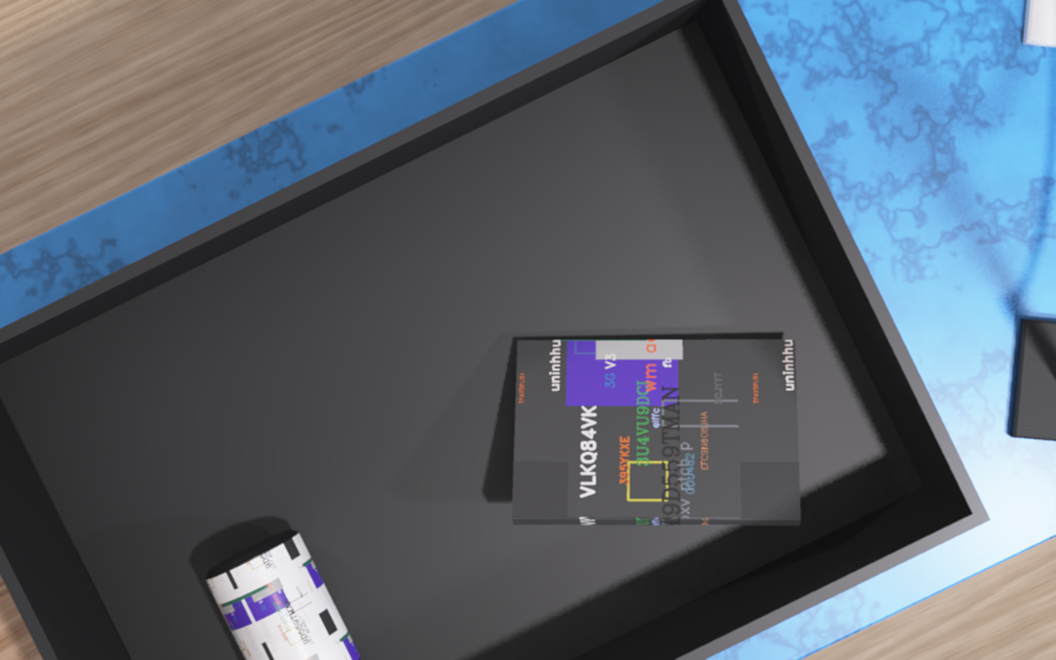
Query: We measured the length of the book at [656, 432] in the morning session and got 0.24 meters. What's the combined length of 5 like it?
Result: 1.2 meters
